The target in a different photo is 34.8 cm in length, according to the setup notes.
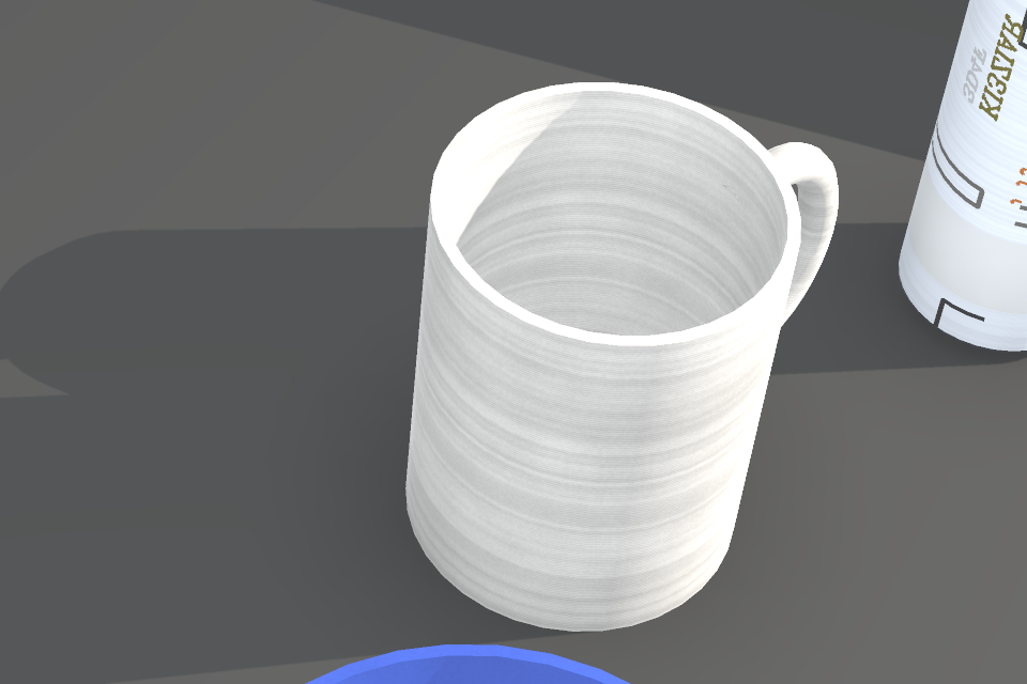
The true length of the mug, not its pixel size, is 13.1 cm.
